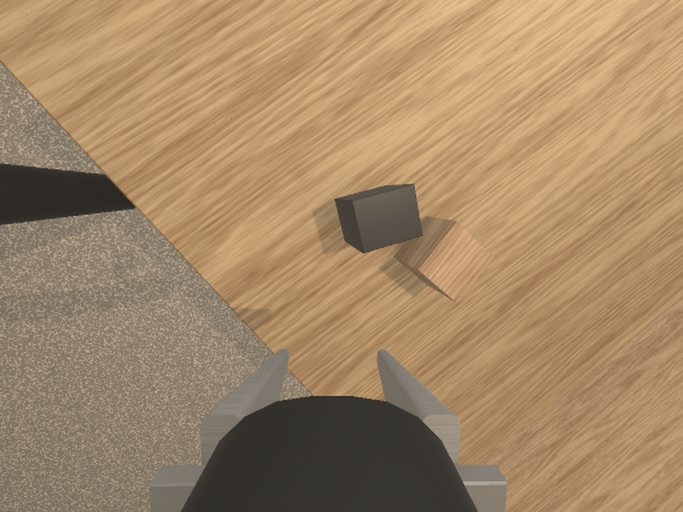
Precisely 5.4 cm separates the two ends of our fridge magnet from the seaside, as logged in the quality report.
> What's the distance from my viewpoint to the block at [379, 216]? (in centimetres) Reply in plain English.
The camera sees the block at [379, 216] at a depth of 23.8 cm.
